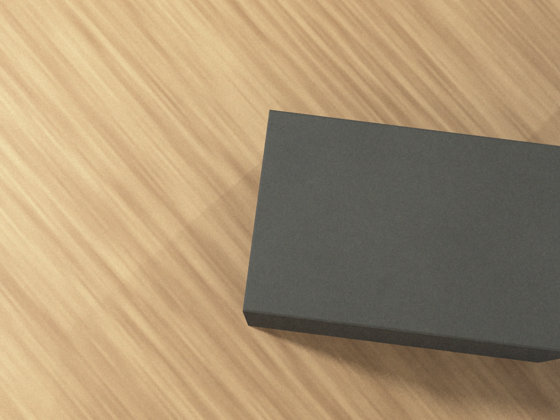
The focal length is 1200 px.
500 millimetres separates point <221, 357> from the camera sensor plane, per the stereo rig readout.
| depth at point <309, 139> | 439 millimetres |
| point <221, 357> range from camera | 500 millimetres |
